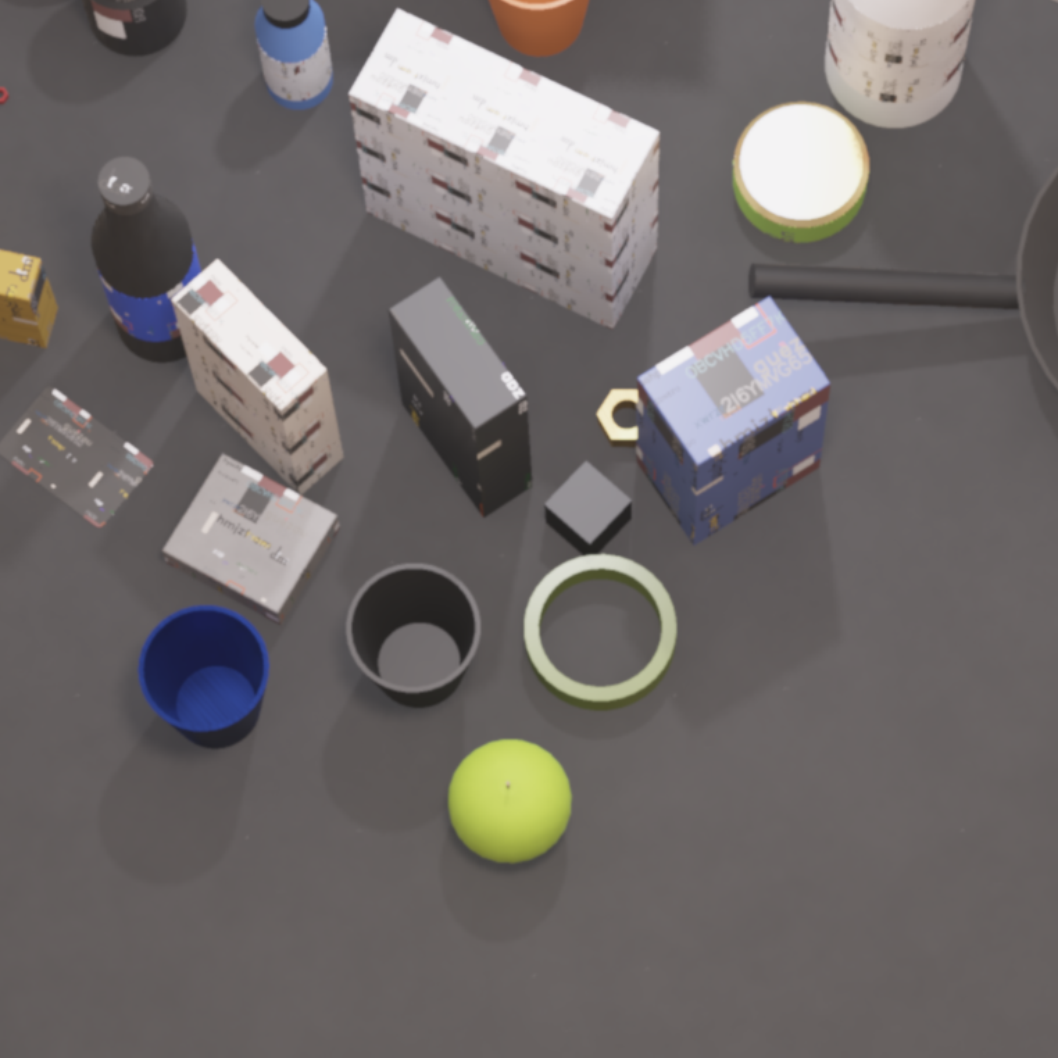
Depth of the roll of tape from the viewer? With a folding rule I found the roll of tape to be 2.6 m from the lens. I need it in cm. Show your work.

Depth = 260.0 cm (as stated)
Answer: 260.0 cm
